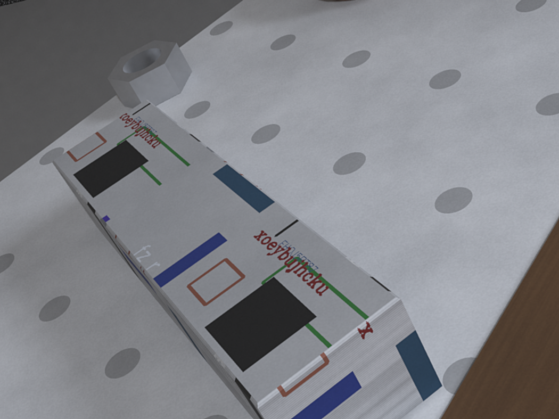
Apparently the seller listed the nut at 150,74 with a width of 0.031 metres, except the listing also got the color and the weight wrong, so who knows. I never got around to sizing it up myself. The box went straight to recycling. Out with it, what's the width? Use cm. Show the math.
Depth ≈ 47.1 cm
Edges: (116, 93), (184, 57)
Size in the image = √((184 − 116)² + (93 − 57)²) = 77 px
Focal length ≈ 980 px
True size = depth × size in the image ÷ focal length = 47.1 × 77 ÷ 980 = 3.7 cm
